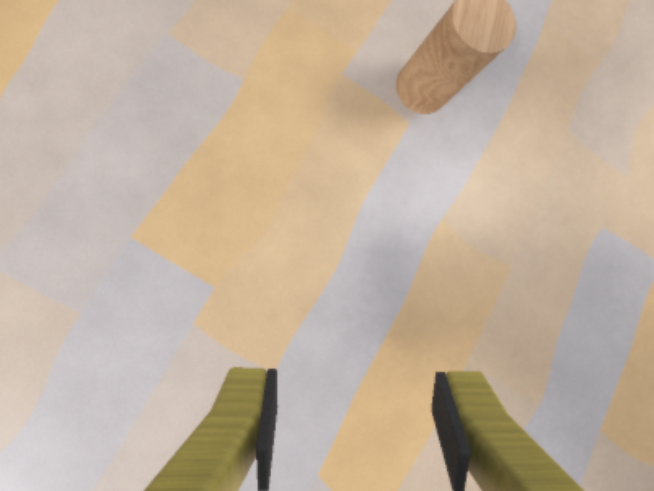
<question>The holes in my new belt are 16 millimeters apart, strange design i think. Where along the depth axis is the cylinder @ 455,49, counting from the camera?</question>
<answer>~280 millimeters.</answer>
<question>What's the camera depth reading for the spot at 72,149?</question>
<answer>~294 millimeters.</answer>
